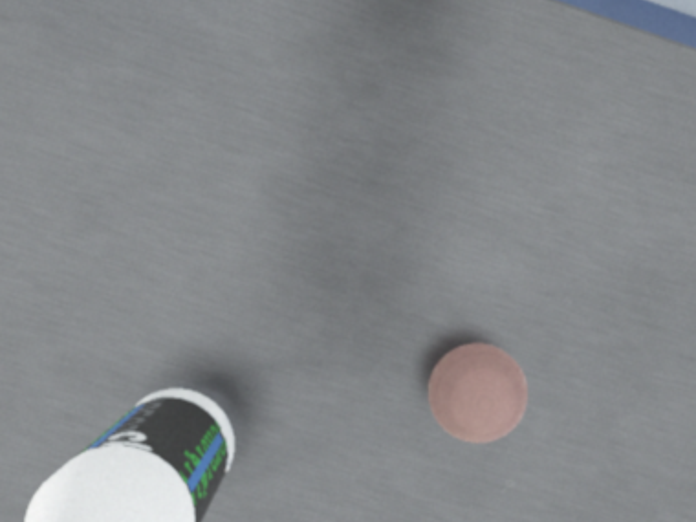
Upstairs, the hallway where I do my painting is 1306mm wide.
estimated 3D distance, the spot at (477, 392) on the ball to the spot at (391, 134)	112mm
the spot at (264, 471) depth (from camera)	349mm
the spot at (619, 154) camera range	341mm
